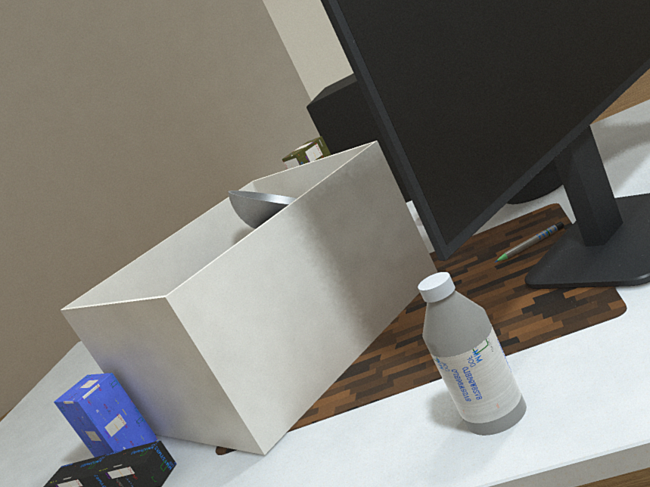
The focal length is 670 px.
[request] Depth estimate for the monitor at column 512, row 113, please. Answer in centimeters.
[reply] 69.2 cm.
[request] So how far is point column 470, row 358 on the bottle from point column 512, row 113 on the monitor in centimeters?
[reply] 27.3 cm.
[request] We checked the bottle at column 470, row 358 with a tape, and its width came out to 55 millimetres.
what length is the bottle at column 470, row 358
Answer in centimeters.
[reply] 15 cm.
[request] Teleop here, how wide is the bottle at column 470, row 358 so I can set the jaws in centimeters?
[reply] 5.5 cm.
